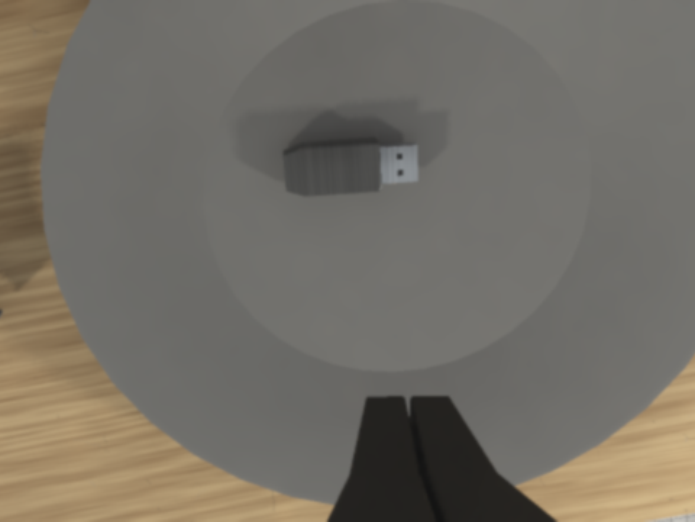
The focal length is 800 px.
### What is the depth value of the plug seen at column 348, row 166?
0.25 m

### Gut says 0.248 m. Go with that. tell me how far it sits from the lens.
0.25 m

